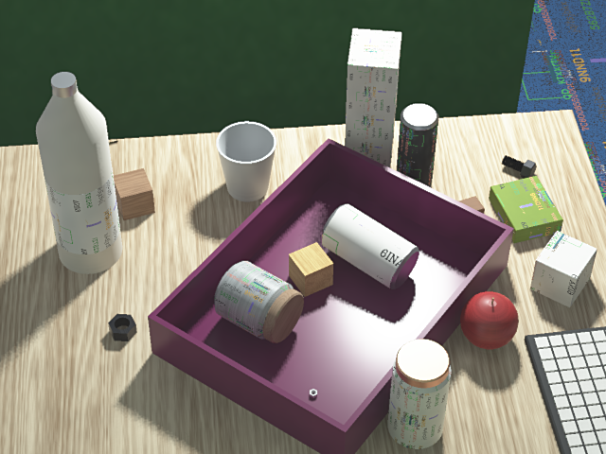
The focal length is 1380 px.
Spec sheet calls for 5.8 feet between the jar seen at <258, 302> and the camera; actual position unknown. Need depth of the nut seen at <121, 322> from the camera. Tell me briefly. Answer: It's 6 feet away.
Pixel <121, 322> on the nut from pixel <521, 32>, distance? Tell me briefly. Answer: 3.1 feet or so.
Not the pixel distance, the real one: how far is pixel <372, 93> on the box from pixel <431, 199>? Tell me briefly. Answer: About 0.5 feet, straight-line.
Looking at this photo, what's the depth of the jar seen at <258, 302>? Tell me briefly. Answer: It's roughly 5.7 feet from the lens.
